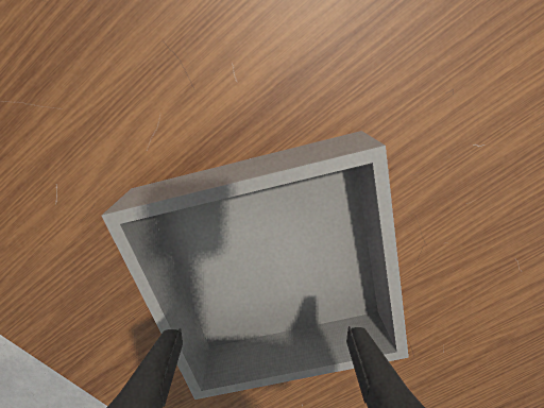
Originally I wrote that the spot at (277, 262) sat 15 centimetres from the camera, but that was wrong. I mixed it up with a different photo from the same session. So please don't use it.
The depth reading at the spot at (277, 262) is 19.9 centimetres.
